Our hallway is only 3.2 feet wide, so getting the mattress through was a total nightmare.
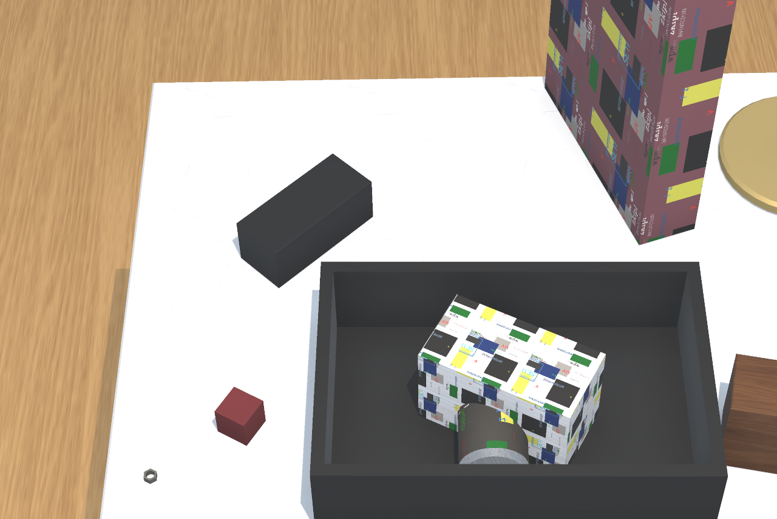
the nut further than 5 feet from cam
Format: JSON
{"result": false}
